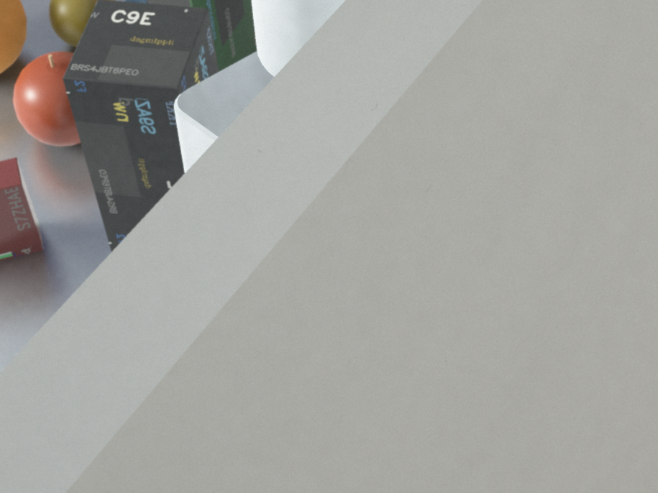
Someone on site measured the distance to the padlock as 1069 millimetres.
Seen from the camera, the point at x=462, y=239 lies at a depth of 283 millimetres.
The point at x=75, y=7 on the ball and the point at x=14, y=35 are 49 millimetres apart.
